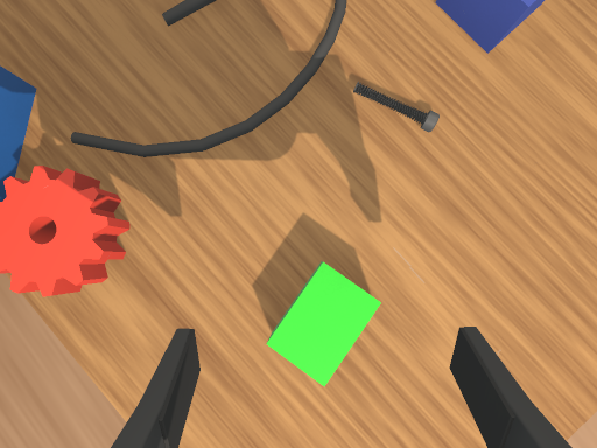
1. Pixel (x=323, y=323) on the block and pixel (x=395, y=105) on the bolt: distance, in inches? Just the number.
4.2
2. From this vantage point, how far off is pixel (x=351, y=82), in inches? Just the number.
7.4
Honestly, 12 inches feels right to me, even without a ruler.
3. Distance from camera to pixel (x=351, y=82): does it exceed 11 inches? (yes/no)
No
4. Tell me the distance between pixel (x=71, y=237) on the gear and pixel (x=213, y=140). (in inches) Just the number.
3
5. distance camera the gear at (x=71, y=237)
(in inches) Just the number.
6.4
